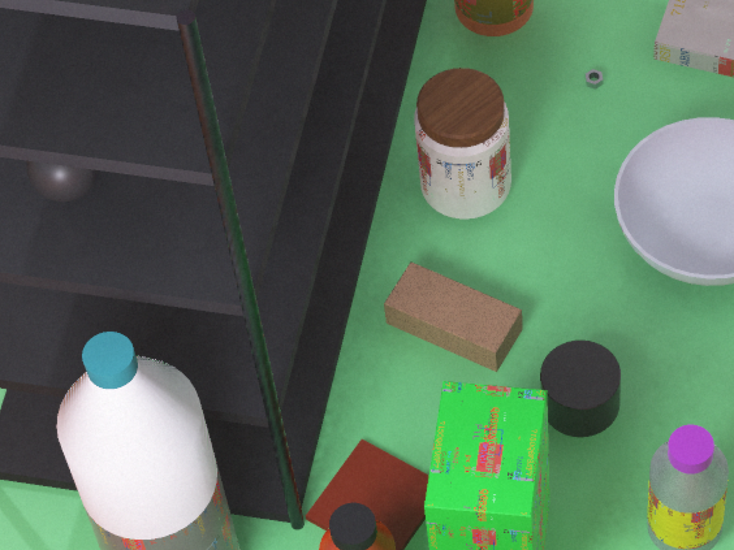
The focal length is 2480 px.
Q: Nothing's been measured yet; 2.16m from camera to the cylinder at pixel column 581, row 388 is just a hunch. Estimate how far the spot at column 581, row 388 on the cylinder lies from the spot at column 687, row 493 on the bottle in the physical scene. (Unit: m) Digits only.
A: 0.14
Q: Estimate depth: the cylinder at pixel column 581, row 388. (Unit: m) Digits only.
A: 1.73
